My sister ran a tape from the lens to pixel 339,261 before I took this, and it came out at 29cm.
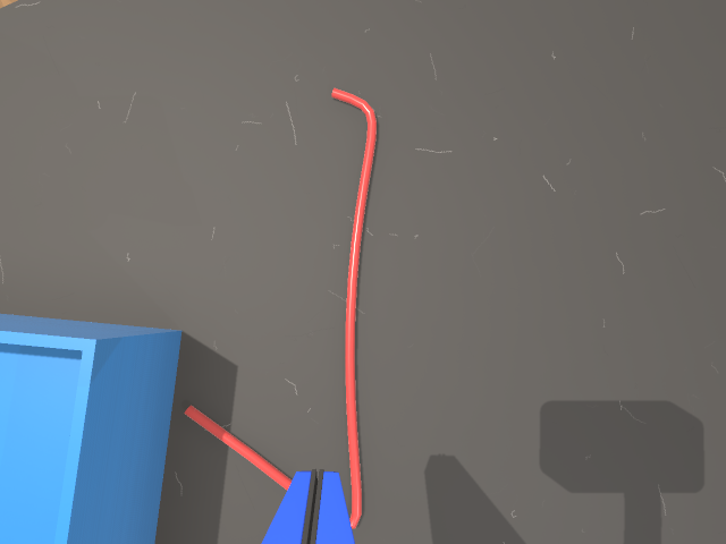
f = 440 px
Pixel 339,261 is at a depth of 29cm.
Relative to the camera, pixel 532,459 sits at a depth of 27.9cm.
